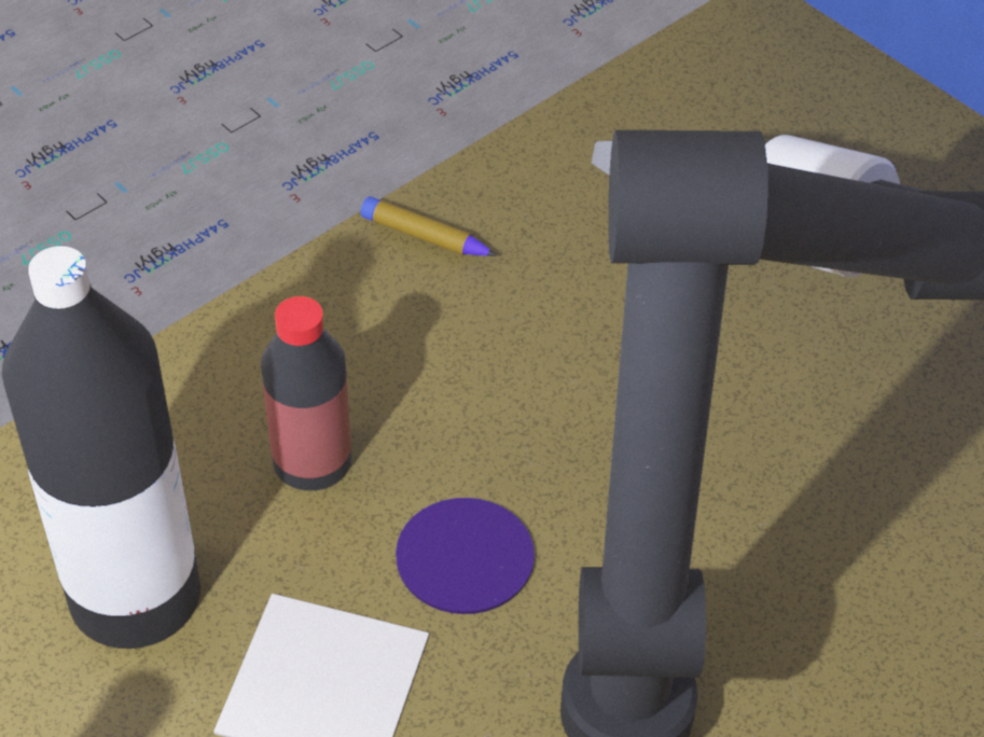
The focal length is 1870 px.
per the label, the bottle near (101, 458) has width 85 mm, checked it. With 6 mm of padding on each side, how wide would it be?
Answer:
97 mm.
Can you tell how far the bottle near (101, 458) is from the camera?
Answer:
1062 mm.
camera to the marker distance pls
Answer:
1429 mm.
